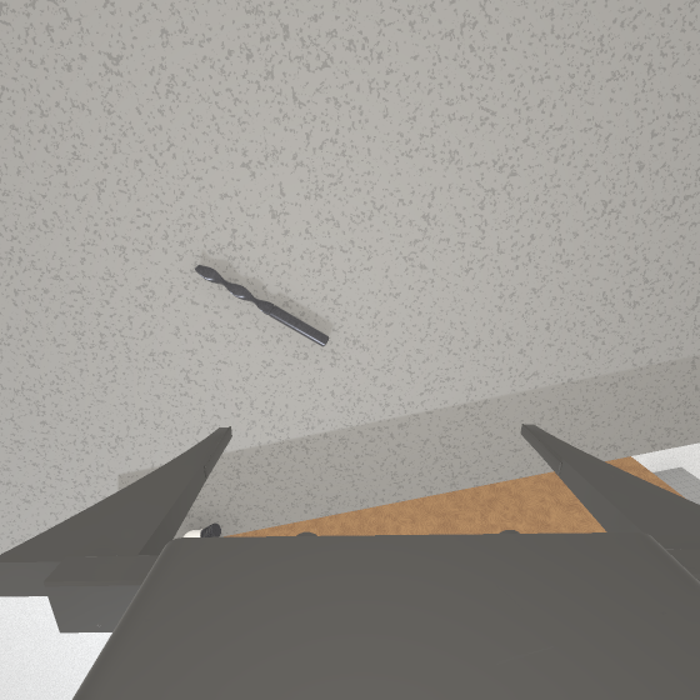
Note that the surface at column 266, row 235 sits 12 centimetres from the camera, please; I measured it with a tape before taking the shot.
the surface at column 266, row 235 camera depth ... 12 centimetres
